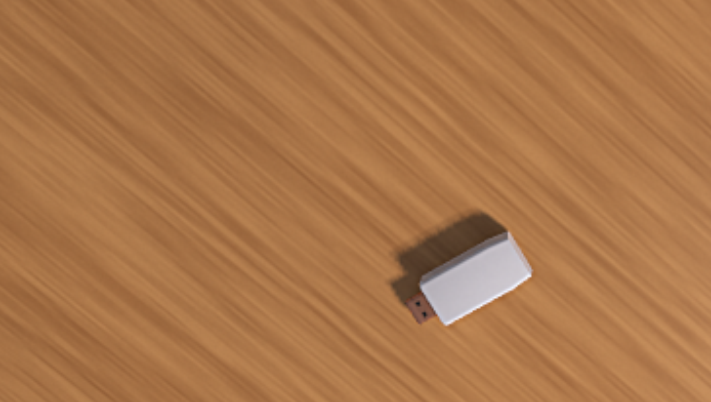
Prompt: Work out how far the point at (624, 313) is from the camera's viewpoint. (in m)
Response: 0.194

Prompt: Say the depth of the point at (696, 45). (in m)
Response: 0.168

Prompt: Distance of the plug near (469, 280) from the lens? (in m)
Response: 0.197

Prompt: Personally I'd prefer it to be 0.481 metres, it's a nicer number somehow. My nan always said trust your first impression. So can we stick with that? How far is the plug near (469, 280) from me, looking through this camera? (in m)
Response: 0.197

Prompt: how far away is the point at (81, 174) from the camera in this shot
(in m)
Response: 0.226

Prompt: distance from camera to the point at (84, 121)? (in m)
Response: 0.221

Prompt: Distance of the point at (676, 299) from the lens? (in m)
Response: 0.189

